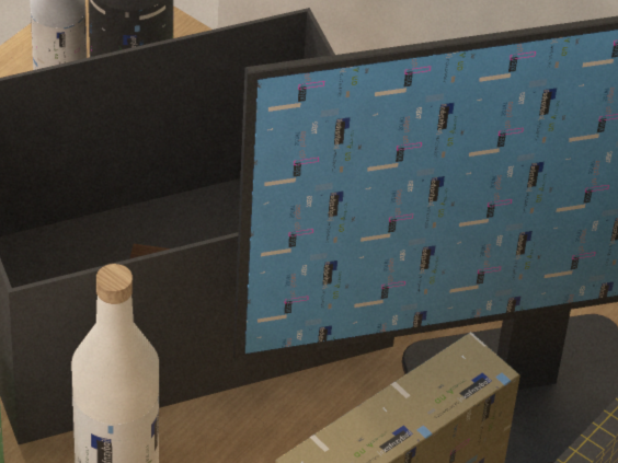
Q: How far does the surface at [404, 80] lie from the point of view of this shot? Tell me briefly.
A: About 201 cm from the camera.
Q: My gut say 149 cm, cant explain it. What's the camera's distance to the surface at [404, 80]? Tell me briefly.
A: Somewhere near 201 cm.
